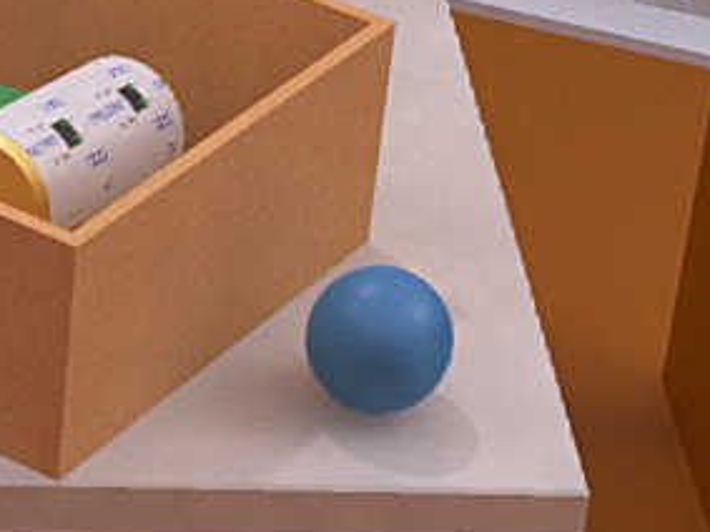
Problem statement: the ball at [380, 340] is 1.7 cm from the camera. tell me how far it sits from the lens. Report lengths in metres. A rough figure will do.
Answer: 1.7 cm can't be right. It looks like about 1.7 m.
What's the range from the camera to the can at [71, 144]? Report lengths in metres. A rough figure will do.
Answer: ~1.7 m.
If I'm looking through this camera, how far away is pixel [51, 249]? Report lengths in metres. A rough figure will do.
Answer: ~1.6 m.
